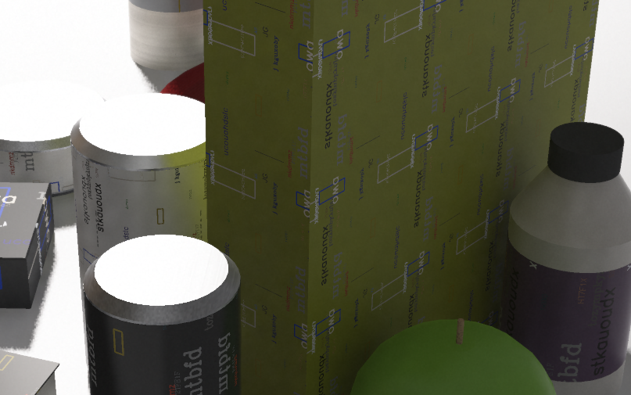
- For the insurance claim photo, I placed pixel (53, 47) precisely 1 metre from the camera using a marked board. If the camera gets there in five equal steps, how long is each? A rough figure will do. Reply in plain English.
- That would be 0.2 metres.
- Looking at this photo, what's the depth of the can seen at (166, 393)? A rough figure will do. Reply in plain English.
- Depth: 0.5 metres.
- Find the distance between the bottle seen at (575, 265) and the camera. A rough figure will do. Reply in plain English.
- The camera is 0.63 metres from the bottle seen at (575, 265).
